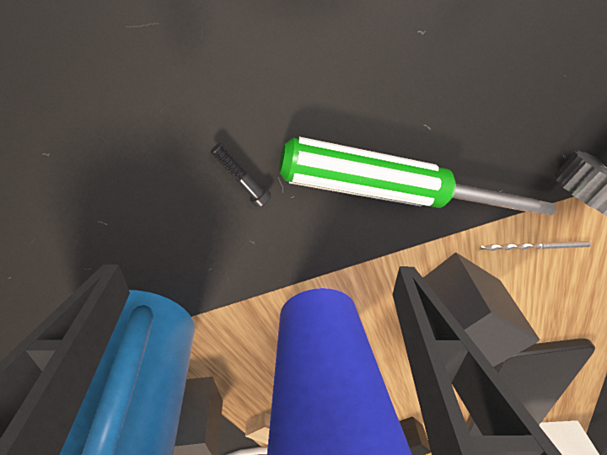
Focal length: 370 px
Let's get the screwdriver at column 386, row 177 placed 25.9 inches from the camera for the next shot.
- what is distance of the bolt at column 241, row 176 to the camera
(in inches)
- about 6.2 inches
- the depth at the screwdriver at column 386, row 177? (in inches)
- about 5.9 inches
